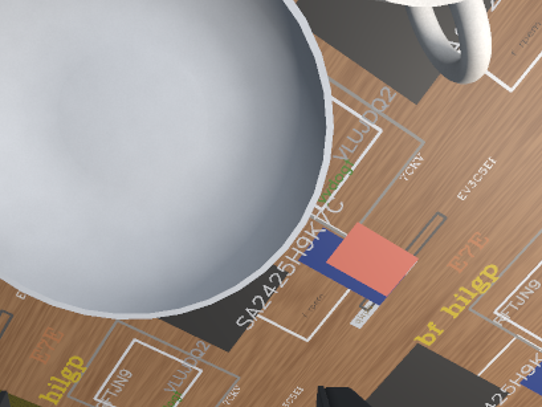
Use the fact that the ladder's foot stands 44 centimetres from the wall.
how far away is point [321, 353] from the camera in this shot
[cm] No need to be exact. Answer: approximately 32 centimetres
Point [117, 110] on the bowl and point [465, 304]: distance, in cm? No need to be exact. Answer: approximately 22 centimetres
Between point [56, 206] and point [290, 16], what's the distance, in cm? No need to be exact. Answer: approximately 14 centimetres
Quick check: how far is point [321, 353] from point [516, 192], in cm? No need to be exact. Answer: approximately 14 centimetres
